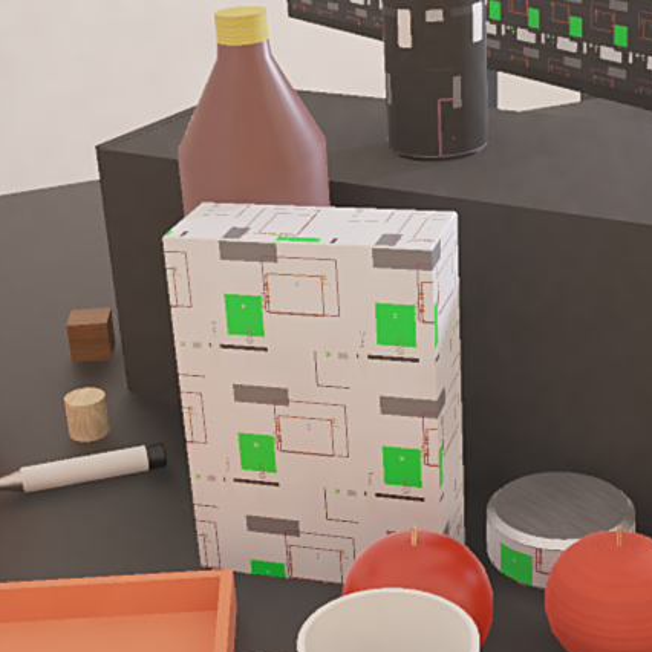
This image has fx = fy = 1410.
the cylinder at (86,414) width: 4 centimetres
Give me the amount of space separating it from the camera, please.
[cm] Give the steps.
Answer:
Real size = 4.0 cm (given)
Edge pixels: (68, 417), (106, 412)
Apparent size = √((106 - 68)² + (417 - 412)²) = 38 px
Distance = focal length · real size / apparent size = 1410 · 4.0 / 38 = 148.4 cm
